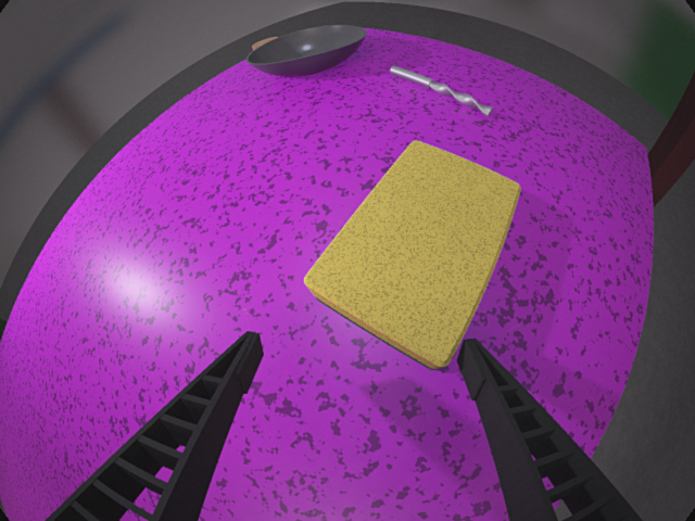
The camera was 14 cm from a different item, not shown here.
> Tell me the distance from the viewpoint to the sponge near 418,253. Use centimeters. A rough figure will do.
That's 11 cm.
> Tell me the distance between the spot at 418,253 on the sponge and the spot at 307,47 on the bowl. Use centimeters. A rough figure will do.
approx 37 cm
